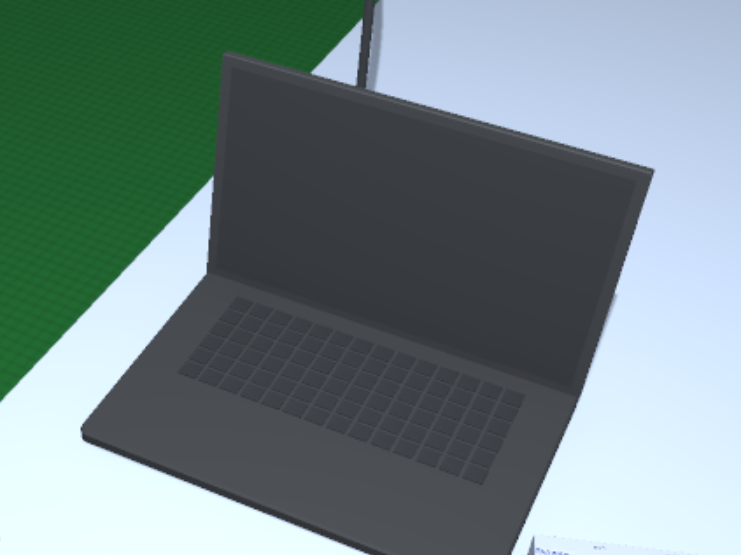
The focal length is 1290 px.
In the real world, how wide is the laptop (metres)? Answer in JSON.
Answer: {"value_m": 0.341}
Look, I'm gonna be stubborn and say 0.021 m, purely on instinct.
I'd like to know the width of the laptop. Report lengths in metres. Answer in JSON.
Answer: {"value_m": 0.341}
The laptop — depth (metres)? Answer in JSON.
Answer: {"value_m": 1.101}
